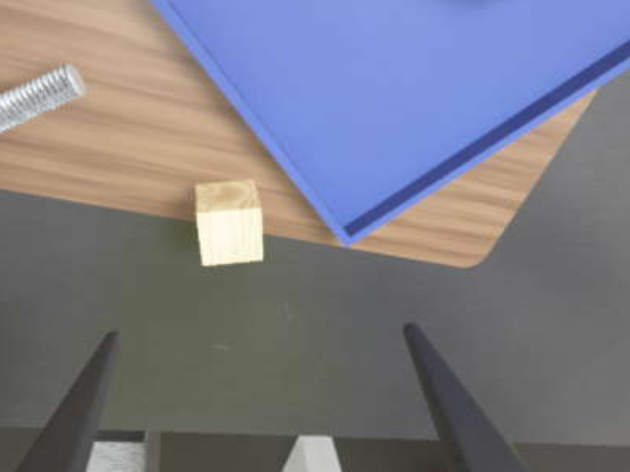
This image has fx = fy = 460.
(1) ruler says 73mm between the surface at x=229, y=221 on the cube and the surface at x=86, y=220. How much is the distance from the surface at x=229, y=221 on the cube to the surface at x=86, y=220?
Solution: 73mm.
